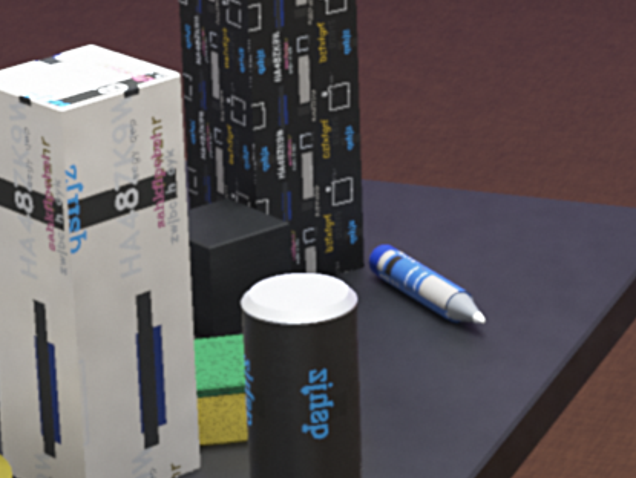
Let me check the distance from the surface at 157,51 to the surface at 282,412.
10.4ft
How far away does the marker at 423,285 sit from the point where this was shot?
5.8ft
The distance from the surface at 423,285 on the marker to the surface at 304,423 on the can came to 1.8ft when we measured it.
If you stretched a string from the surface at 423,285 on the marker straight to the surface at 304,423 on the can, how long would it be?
1.8ft
